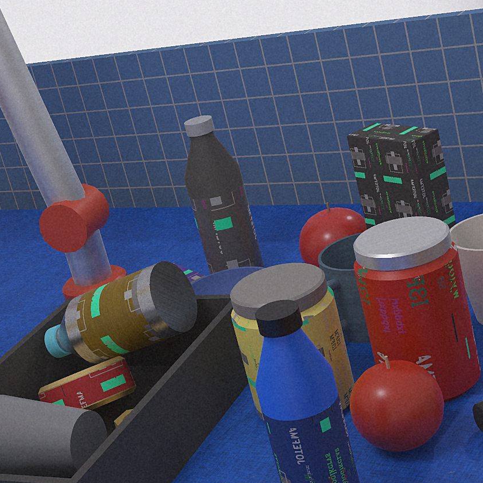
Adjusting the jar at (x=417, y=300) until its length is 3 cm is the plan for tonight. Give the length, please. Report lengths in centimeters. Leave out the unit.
12.7
